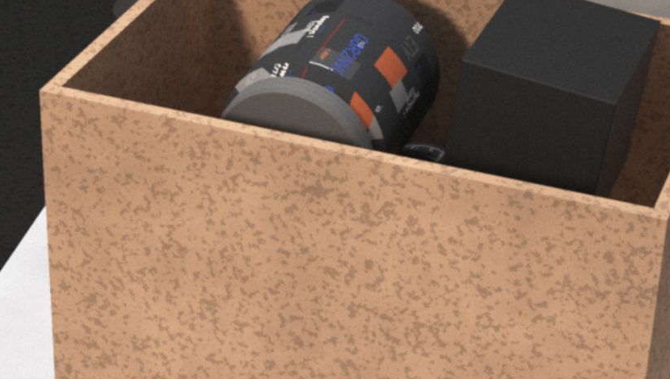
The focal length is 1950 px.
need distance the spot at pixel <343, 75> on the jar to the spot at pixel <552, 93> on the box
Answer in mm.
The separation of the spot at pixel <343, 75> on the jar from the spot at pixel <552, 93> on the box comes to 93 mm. The 3D distance between the spot at pixel <343, 75> on the jar and the spot at pixel <552, 93> on the box comes to 93 mm.
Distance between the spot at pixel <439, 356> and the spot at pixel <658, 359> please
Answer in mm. From the spot at pixel <439, 356> to the spot at pixel <658, 359> it is 91 mm.
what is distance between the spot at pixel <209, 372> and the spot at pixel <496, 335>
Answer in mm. From the spot at pixel <209, 372> to the spot at pixel <496, 335> it is 139 mm.
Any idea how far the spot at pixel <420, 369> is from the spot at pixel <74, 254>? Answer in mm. The vector from the spot at pixel <420, 369> to the spot at pixel <74, 254> has a length of 161 mm.
